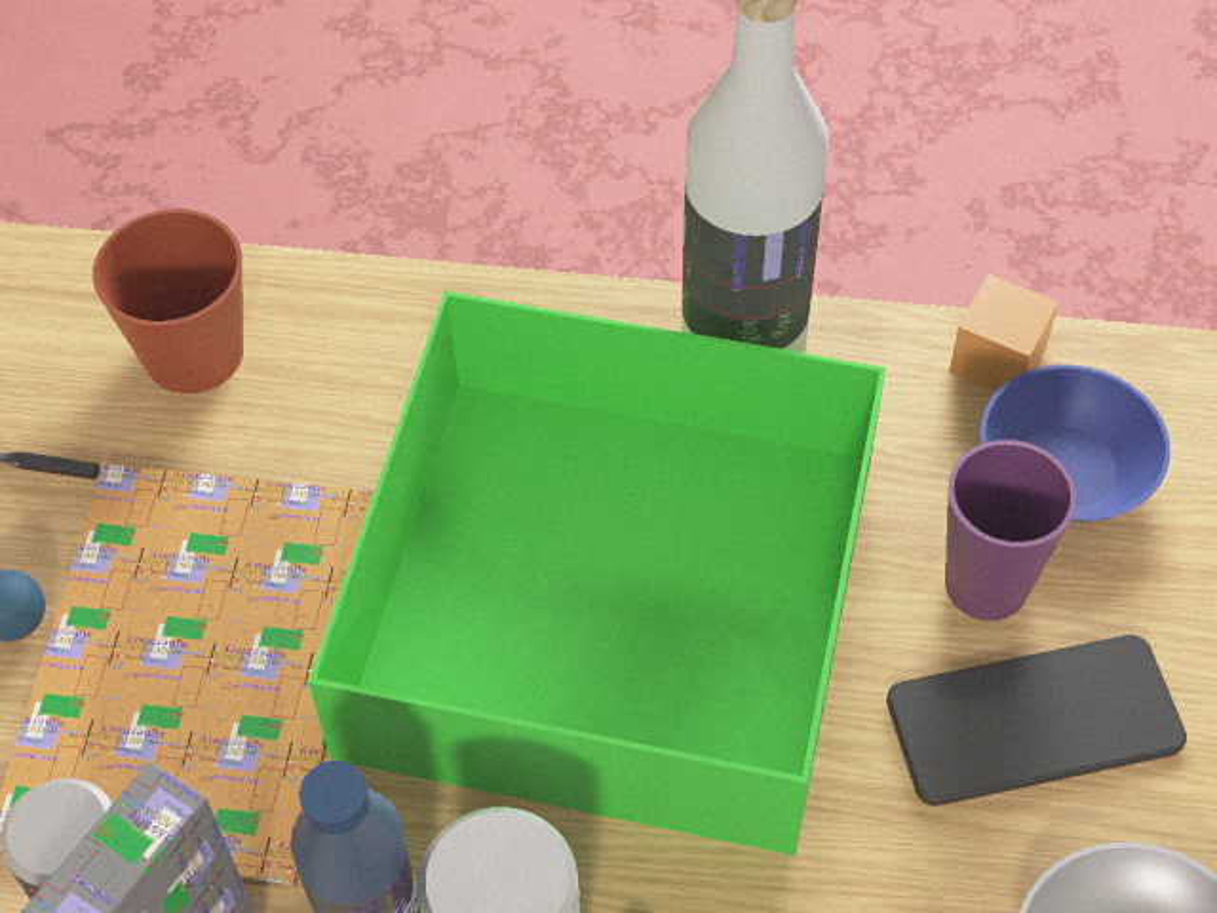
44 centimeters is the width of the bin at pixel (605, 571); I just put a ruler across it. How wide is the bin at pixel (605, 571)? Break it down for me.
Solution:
Physical span = 44.0 cm, as given
There's nothing to calculate: the width is 44.0 cm.
